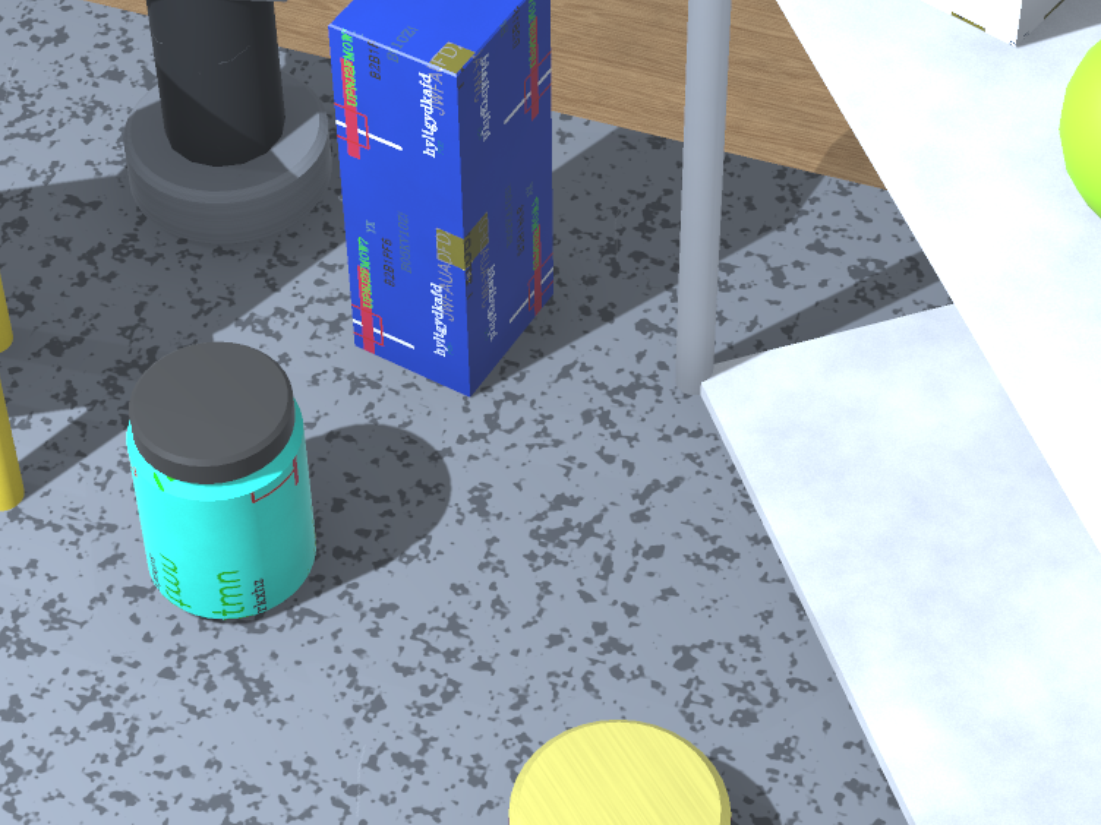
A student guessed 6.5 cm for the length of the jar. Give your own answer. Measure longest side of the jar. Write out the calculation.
Depth ≈ 117.0 cm
Opposite edges: (205, 342), (234, 617)
Span in pixels = √((234 - 205)² + (617 - 342)²) = 277 px
Focal length ≈ 2840 px
Real span = depth · span in pixels / focal length = 117.0 · 277 / 2840 = 11.4 cm
